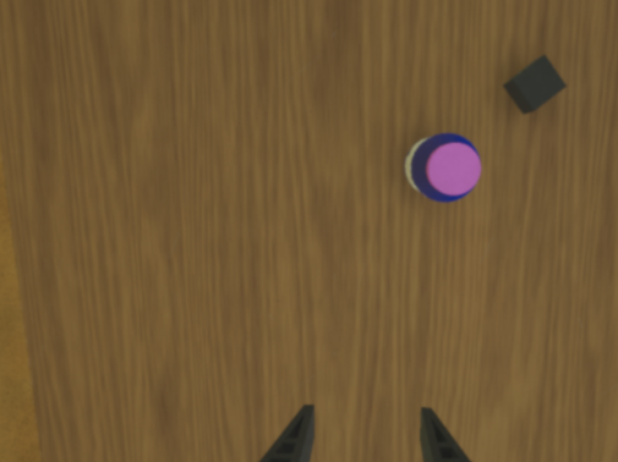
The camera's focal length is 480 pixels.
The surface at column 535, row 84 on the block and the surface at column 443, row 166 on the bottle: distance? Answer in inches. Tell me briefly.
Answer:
About 5 in, straight-line.
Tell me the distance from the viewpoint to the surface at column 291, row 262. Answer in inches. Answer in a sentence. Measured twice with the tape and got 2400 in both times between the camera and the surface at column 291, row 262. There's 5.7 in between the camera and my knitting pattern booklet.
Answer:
I think there's been a mix-up: it looks like 16.4 in, not 2400 in.
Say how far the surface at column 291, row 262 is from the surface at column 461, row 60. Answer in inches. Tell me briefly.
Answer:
Close to 8.4 in.
